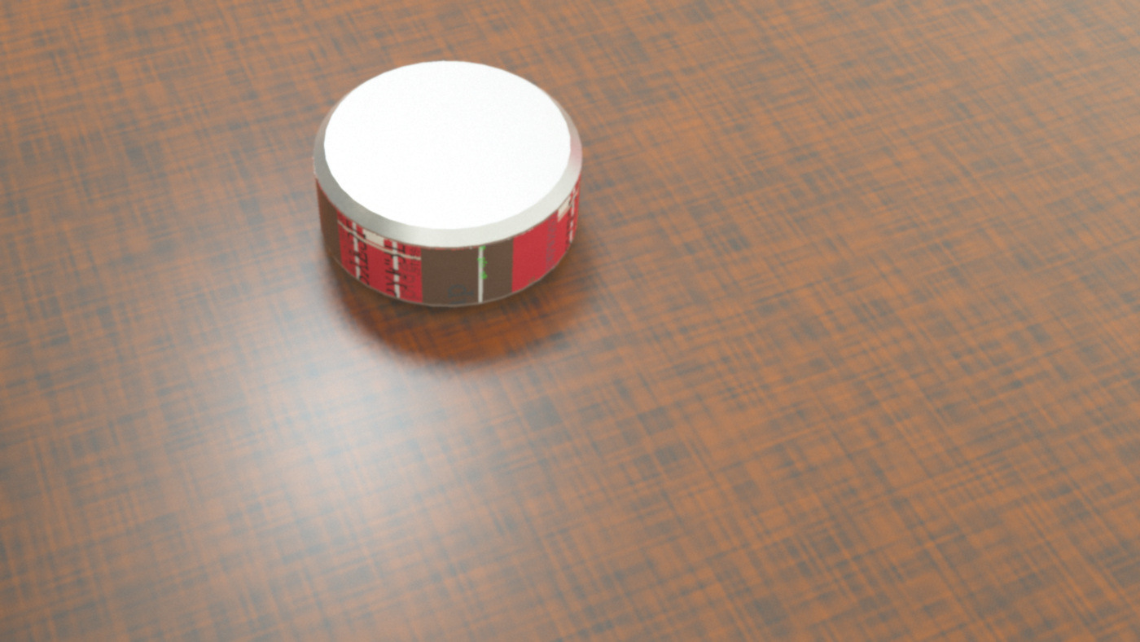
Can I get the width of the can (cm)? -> ~8.2 centimeters
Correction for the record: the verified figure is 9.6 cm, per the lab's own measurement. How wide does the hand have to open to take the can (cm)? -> 9.6 centimeters
